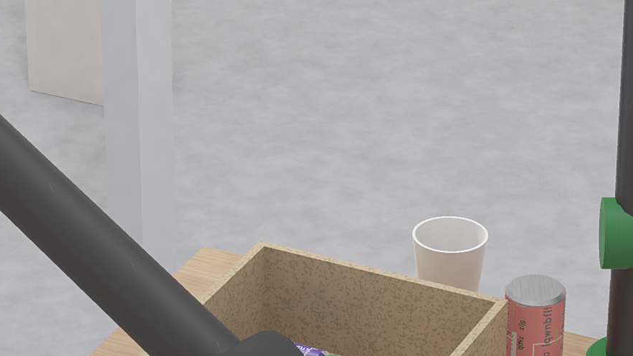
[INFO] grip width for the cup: 0.3 ft
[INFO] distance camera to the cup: 10 ft
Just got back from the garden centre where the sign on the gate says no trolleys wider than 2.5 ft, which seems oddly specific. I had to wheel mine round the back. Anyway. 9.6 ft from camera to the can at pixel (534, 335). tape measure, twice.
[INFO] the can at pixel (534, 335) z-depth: 9.6 ft
